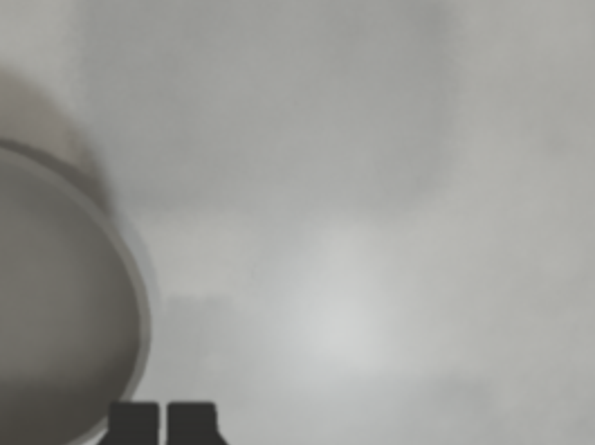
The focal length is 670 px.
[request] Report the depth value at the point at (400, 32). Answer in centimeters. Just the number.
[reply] 17.8
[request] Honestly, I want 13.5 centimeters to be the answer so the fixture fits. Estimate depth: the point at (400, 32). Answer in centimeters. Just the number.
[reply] 17.8
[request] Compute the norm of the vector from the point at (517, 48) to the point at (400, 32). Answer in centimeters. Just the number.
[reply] 3.6
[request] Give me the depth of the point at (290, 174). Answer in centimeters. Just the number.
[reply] 19
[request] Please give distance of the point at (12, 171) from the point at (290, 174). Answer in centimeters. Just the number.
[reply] 7.6
